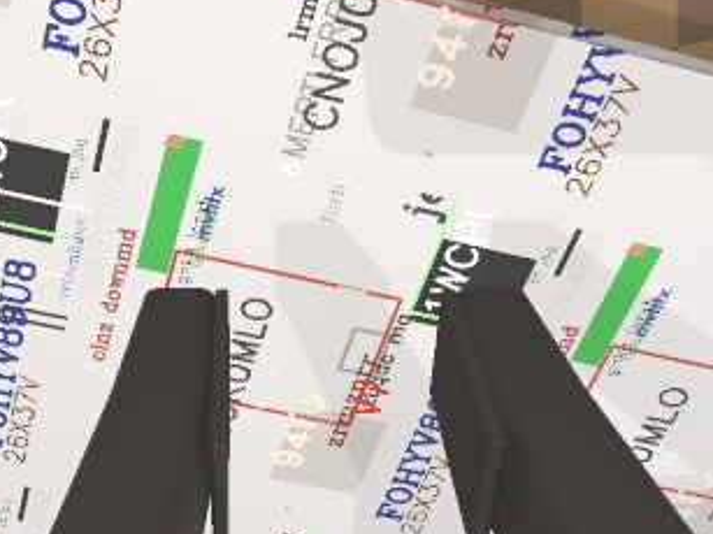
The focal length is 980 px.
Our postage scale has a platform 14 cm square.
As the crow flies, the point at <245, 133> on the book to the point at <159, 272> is 3 cm.
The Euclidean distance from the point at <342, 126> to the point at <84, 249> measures 5 cm.
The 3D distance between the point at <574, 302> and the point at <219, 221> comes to 6 cm.
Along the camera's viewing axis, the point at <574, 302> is 17 cm out.
